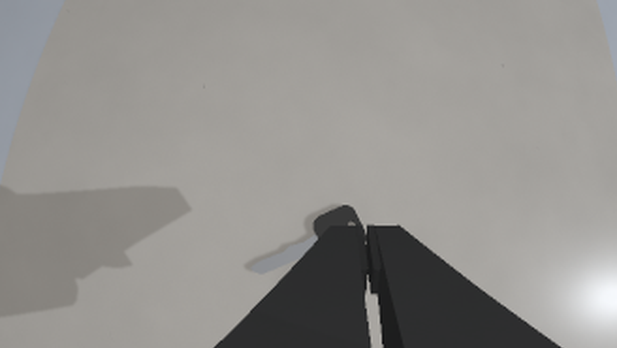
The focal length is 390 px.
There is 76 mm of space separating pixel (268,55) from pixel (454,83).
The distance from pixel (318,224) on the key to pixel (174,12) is 106 mm.
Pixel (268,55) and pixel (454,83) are 76 mm apart.
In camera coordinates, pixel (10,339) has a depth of 119 mm.
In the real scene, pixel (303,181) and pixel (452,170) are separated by 56 mm, point to point.
